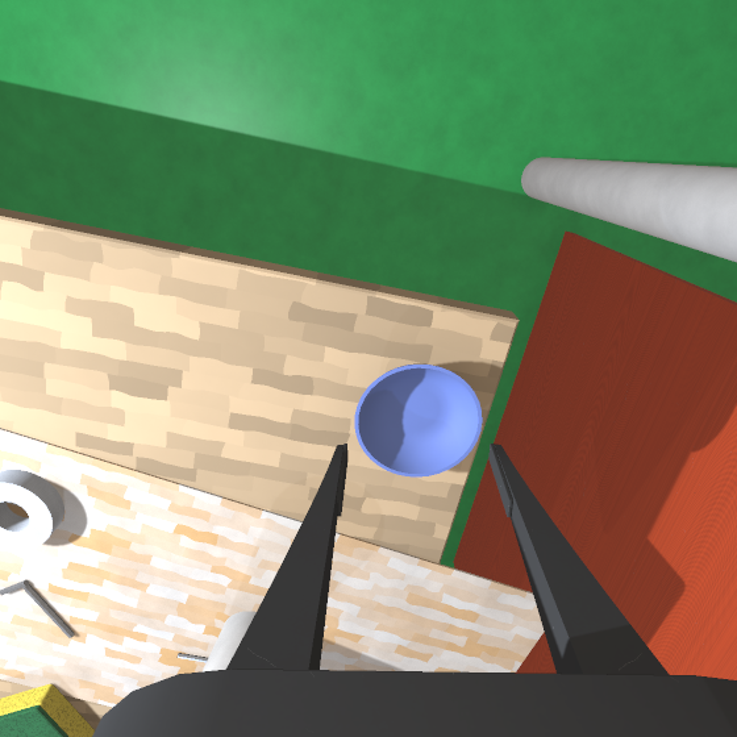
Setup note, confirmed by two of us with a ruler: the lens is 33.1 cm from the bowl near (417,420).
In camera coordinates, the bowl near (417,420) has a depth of 33.1 cm.
